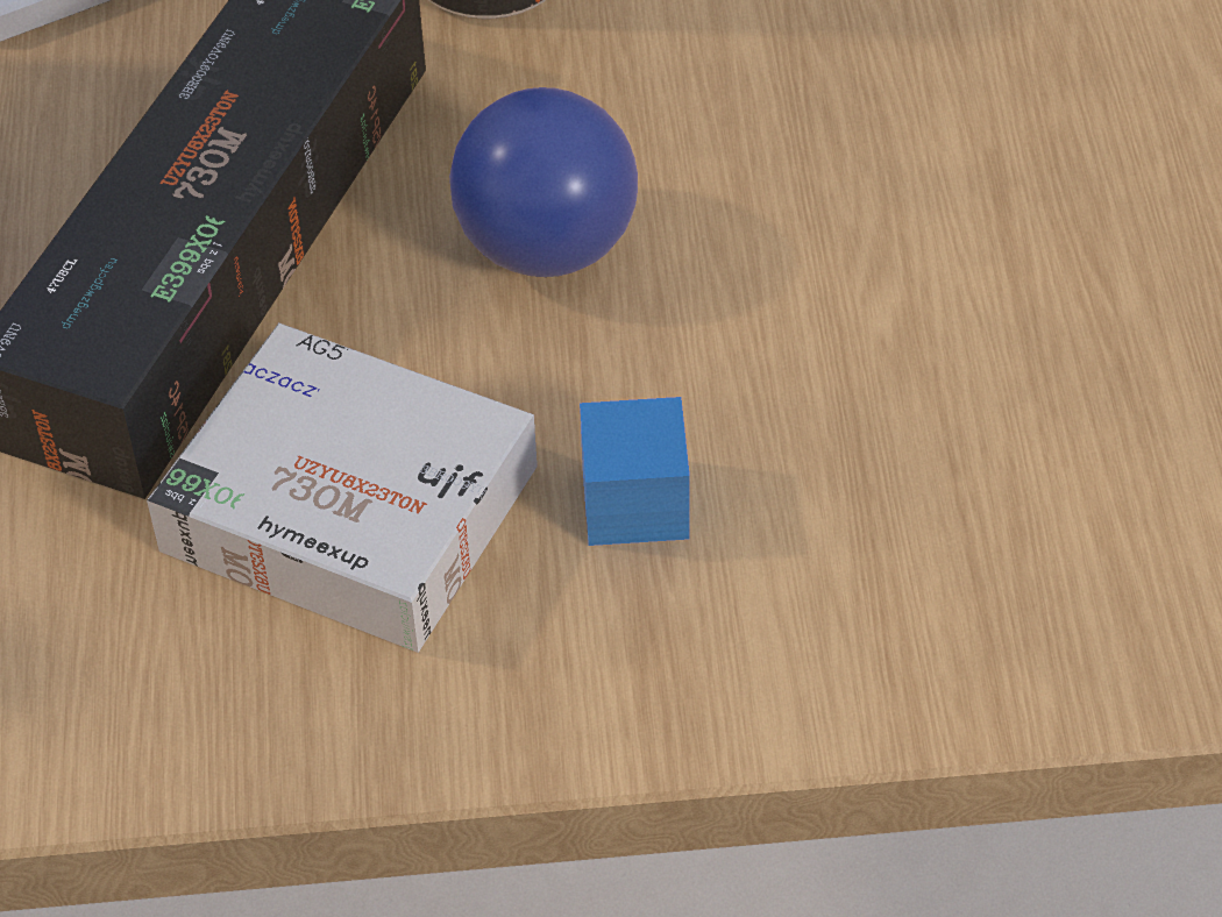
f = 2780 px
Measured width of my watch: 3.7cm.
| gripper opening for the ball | 5.5cm |
